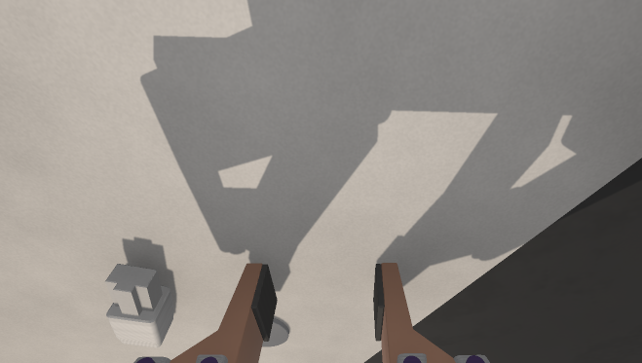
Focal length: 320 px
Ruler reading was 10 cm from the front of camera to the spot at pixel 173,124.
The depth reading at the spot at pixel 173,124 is 10 cm.
